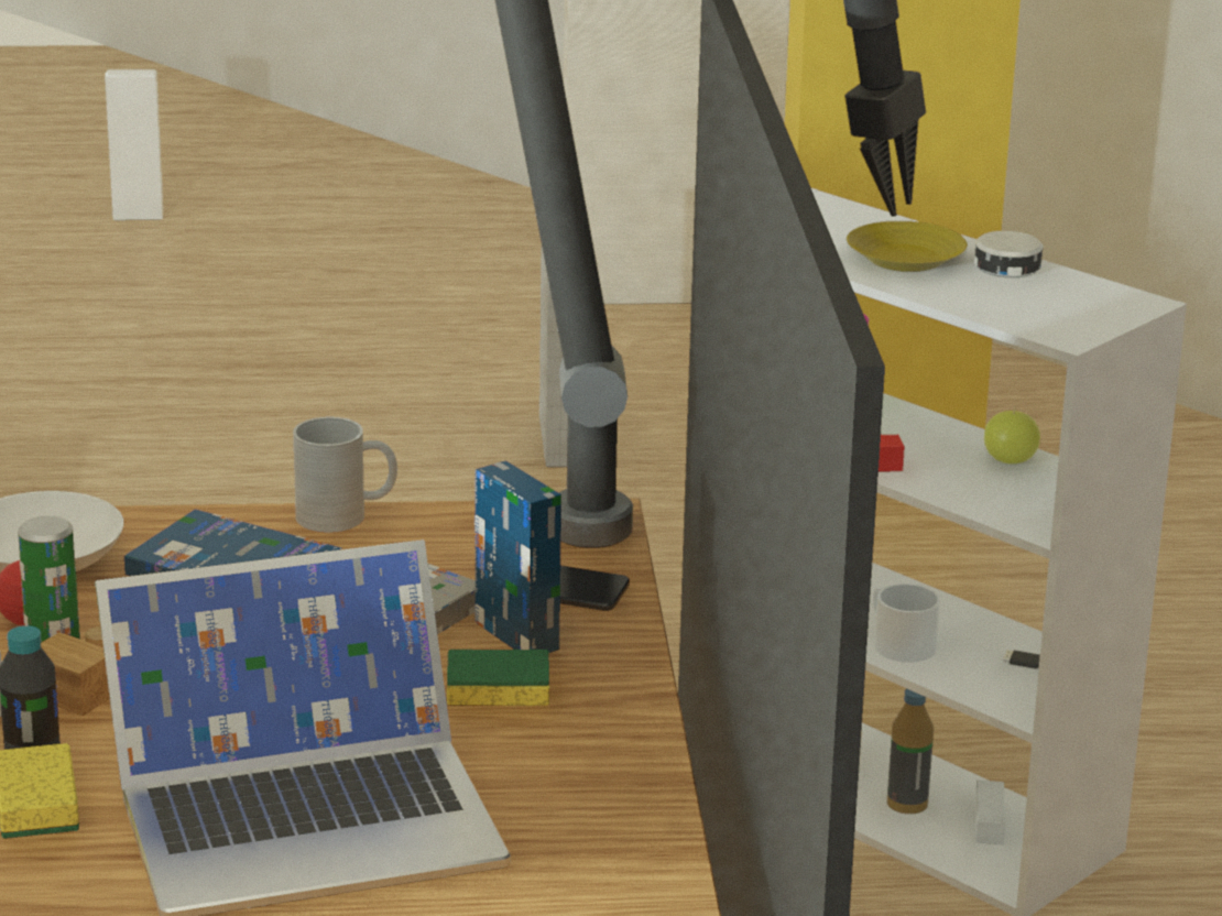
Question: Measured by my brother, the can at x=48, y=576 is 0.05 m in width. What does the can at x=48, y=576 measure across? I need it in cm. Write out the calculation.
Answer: True size = 5.0 cm (as stated)
Answer: 5.0 cm
